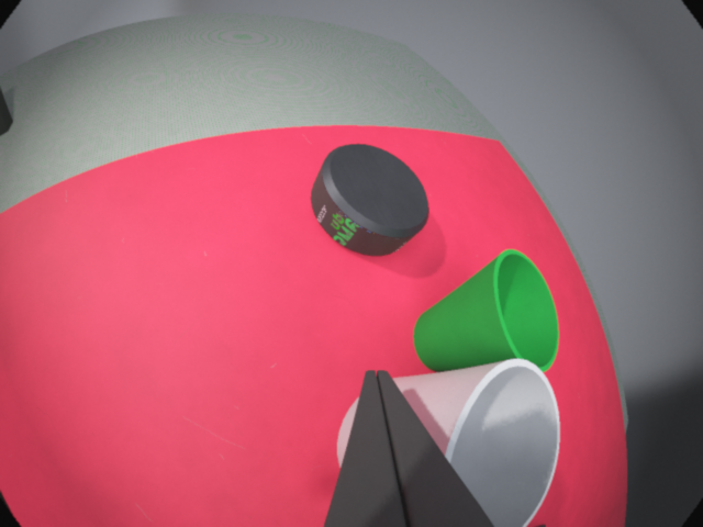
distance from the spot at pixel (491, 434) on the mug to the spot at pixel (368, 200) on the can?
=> 16.4 cm
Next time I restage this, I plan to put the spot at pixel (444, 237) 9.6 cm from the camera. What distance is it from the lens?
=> 23 cm
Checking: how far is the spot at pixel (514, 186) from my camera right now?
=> 37.9 cm
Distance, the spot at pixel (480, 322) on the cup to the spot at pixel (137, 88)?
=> 237.4 cm
